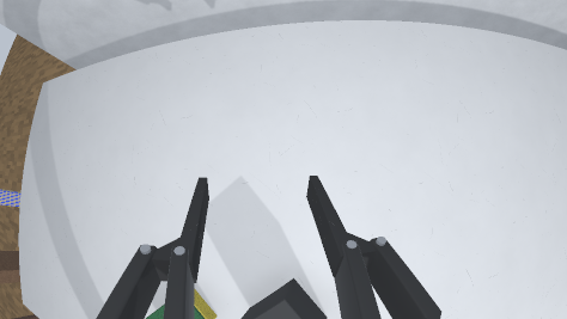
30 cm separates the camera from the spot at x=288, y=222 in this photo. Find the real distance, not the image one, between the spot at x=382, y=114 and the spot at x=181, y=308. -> 30.3 cm
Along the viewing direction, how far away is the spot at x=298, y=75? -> 33.2 cm
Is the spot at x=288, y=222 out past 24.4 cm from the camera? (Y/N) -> Y
